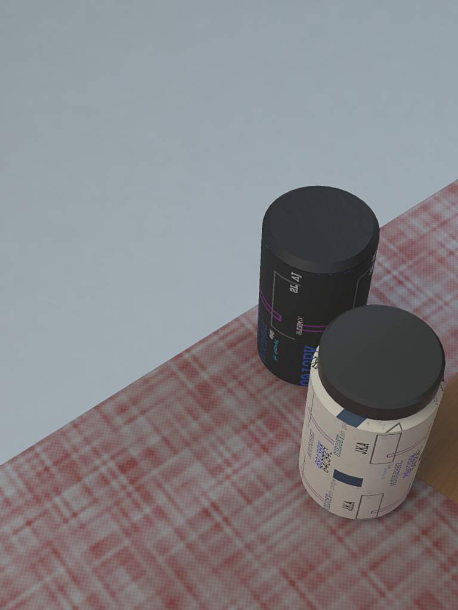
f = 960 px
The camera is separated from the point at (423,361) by 0.474 meters.
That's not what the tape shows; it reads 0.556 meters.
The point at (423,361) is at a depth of 0.556 meters.
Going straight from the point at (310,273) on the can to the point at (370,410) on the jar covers 0.108 meters.
